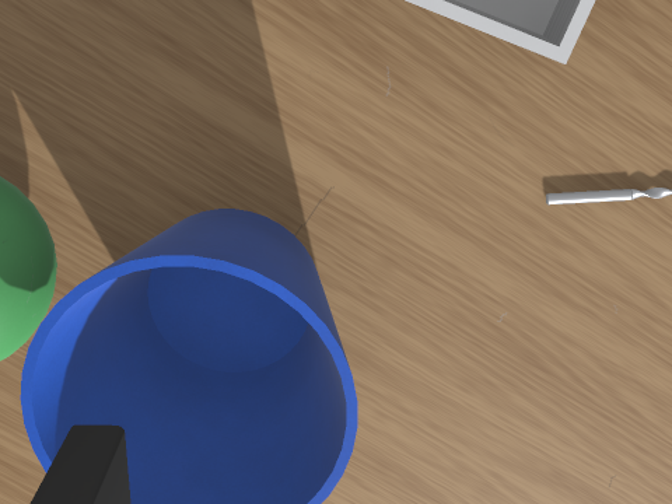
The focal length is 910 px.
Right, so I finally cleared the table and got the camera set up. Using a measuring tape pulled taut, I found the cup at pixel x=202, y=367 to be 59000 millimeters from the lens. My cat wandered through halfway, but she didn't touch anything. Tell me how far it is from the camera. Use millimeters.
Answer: That 59000 millimeters doesn't fit this picture. I'd estimate 321 millimeters.
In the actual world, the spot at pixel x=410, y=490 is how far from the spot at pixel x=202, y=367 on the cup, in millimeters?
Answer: 93 millimeters.
